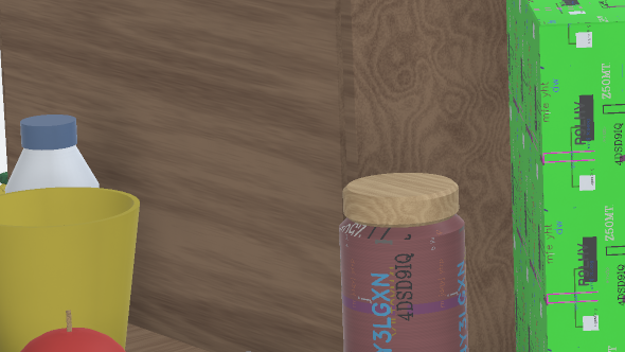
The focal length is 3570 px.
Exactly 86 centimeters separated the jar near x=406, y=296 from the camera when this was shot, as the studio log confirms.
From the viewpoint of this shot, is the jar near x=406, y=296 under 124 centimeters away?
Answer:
Yes
